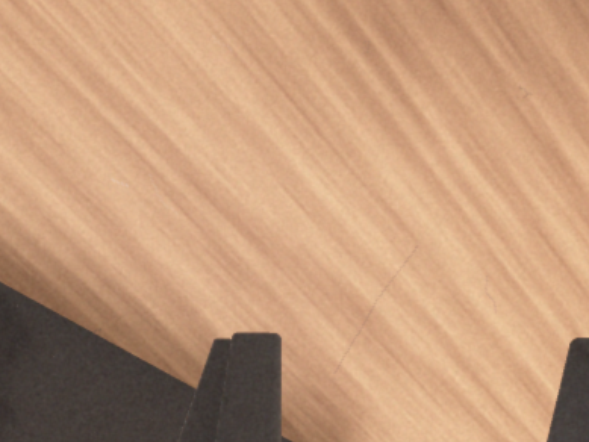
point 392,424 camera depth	21 cm.
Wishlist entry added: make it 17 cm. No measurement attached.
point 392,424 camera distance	21 cm.
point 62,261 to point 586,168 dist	18 cm.
